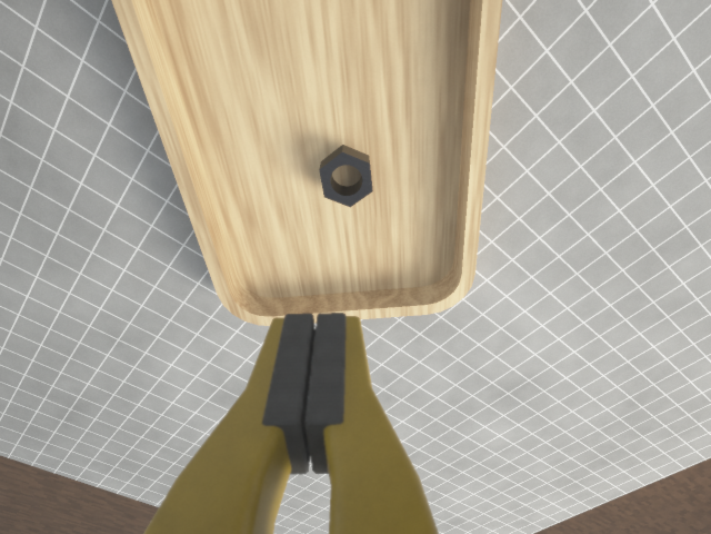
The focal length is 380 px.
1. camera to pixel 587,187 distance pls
~8.5 inches.
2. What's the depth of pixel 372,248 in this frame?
~9.2 inches.
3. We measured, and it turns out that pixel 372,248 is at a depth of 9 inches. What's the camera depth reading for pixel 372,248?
9 inches.
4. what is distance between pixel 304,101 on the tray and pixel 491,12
~3.4 inches.
